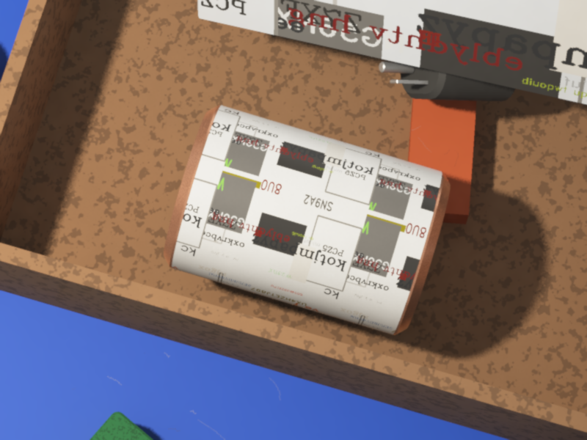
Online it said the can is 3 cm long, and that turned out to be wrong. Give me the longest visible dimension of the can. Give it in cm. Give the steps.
Depth ≈ 90.2 cm
Edge pixels: (181, 182), (431, 257)
Apparent size = √((431 − 181)² + (257 − 182)²) = 261 px
Focal length ≈ 2150 px
Actual size = depth × apparent size ÷ focal length = 90.2 × 261 ÷ 2150 = 10.9 cm
